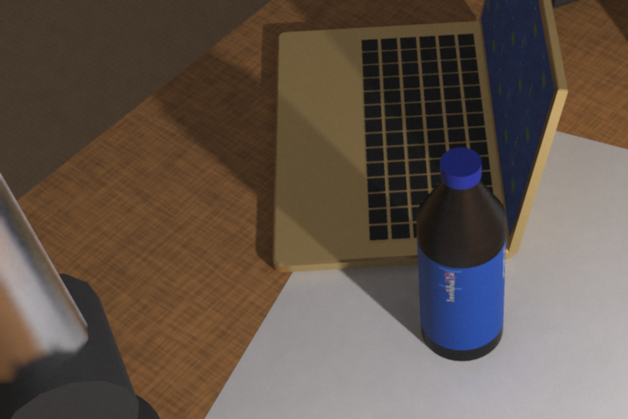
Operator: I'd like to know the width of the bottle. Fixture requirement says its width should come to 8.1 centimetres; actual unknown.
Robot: 6.6 centimetres
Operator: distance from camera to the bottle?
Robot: 102.7 centimetres
